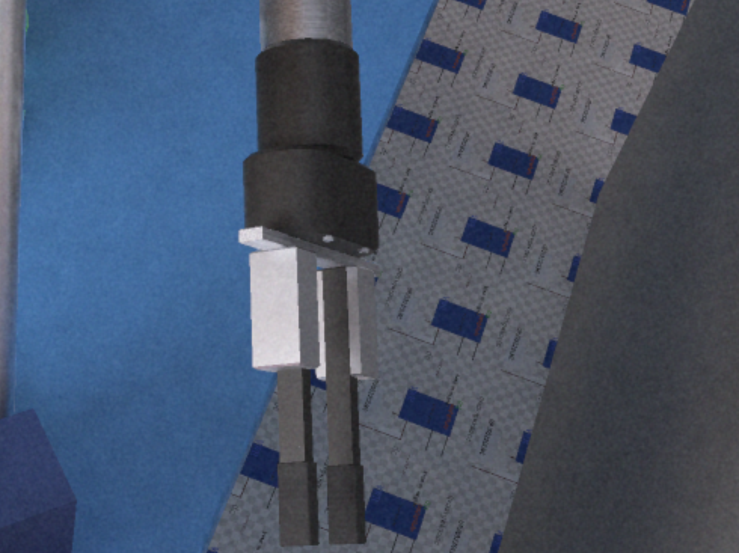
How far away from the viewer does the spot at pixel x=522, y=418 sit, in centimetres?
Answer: 190.5
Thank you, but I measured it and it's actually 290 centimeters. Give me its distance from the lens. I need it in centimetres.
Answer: 290
